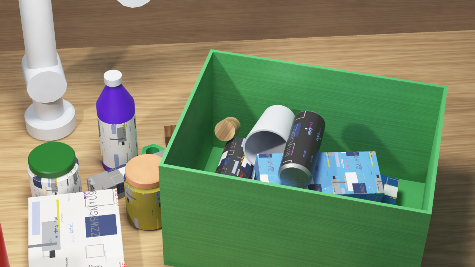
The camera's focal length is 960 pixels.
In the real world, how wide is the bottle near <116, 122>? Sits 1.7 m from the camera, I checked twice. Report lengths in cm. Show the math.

Depth = 170.0 cm (as stated)
Edge pixels: (97, 121), (135, 117)
Size in pixels = √((135 - 97)² + (121 - 117)²) = 38 px
True size = depth × size in pixels / focal length = 170.0 × 38 / 960 = 6.7 cm
